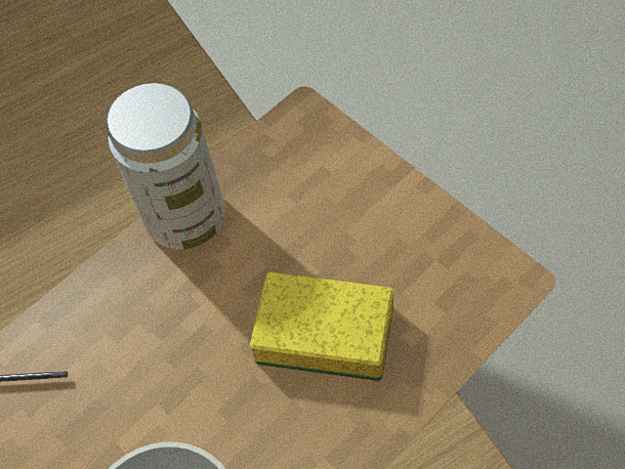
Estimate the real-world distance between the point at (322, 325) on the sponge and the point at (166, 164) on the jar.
Approximately 15.4 cm

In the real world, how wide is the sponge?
Approximately 6.6 cm

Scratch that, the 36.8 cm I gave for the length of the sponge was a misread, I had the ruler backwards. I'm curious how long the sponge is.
Approximately 9.5 cm

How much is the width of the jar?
Approximately 6.1 cm

